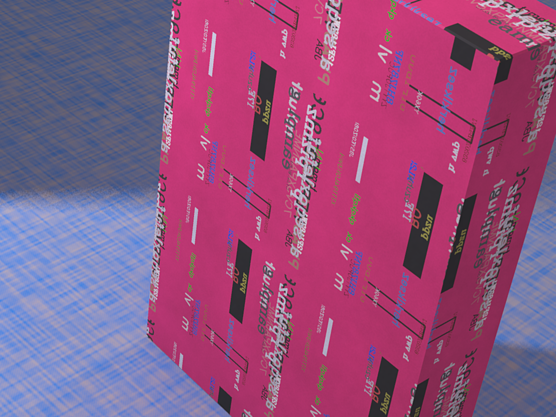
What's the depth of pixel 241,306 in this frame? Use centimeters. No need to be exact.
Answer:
66 centimetres
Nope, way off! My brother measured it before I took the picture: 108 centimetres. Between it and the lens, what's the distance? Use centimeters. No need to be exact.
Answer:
108 centimetres
